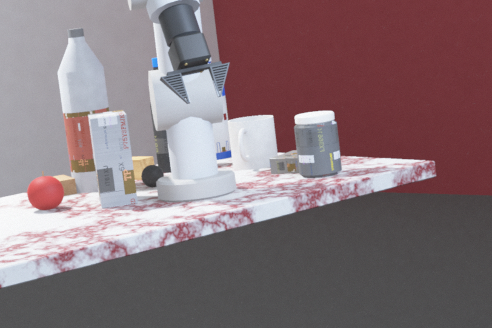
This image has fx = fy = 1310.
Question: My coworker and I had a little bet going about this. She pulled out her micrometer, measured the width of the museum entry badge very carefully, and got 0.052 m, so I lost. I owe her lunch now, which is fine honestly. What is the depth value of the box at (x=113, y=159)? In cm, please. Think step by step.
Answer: True size ≈ 6.5 cm
Endpoints: (94, 161), (132, 156)
Size in the image = √((132 − 94)² + (161 − 156)²) = 38 px
Depth = focal length × true size / size in the image = 1310 × 6.5 / 38 = 224.1 cm
